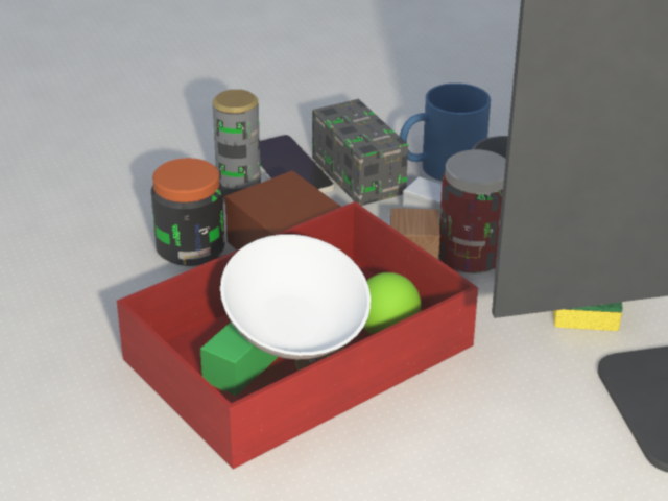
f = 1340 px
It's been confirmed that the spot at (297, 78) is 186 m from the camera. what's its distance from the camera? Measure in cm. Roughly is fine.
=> It looks closer to 186cm, so I'd double-check that 186 m.
